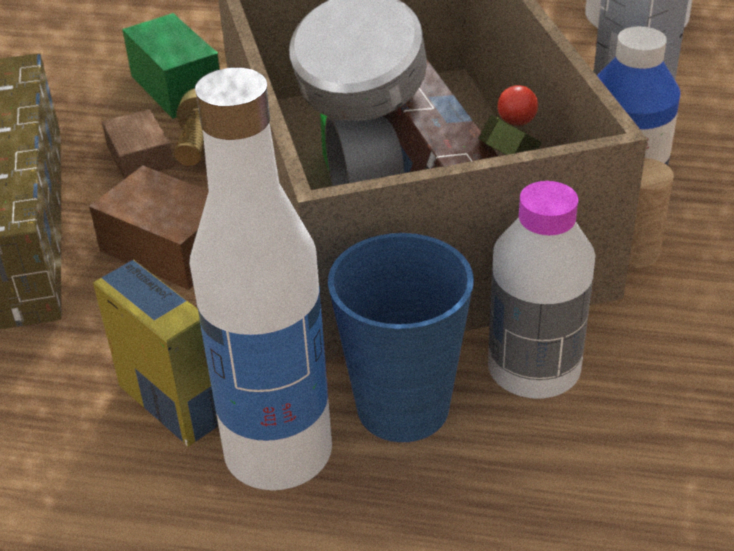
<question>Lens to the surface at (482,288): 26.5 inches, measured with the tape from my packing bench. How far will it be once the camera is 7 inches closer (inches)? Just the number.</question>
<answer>19.5</answer>
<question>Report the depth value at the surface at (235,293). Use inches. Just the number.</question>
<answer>20.3</answer>
